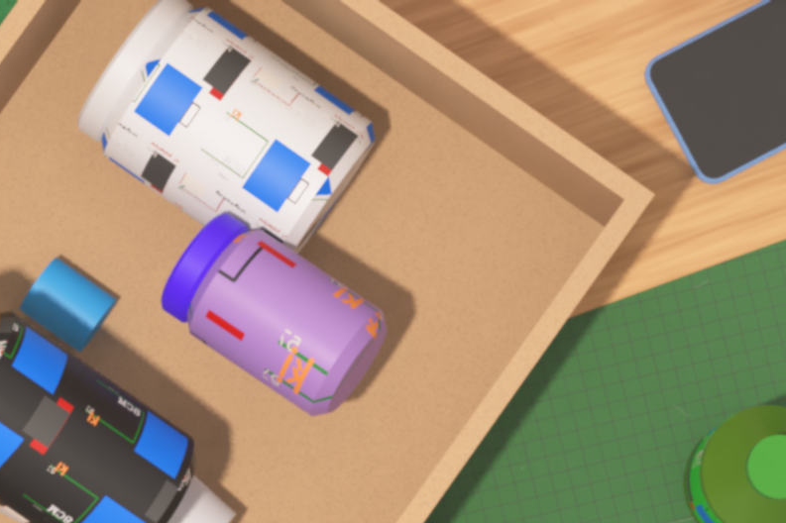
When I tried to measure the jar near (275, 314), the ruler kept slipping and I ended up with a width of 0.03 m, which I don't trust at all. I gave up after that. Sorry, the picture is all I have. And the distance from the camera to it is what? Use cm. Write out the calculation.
Real span ≈ 6.0 cm
Opposite edges: (238, 366), (308, 261)
Span in the image = √((308 − 238)² + (366 − 261)²) = 126 px
Focal length ≈ 4690 px
Distance = focal length × real span ÷ span in the image = 4690 × 6.0 ÷ 126 = 223.3 cm
